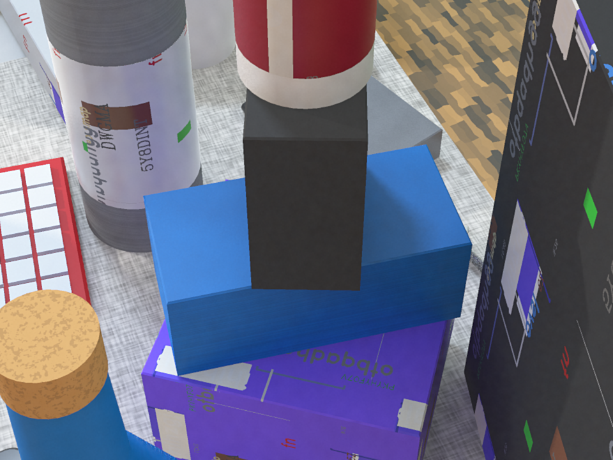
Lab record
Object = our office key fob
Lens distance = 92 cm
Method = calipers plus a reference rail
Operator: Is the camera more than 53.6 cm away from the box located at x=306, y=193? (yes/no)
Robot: no
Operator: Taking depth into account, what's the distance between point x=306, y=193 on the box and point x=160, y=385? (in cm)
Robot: 14.2
